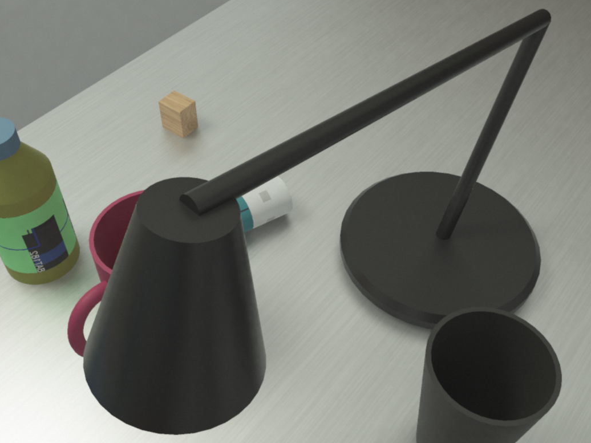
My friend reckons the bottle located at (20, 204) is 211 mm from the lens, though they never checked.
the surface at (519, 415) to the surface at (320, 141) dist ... 220 mm
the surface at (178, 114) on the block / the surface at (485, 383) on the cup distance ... 355 mm
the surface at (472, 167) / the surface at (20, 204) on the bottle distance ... 322 mm
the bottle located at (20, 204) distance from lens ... 457 mm
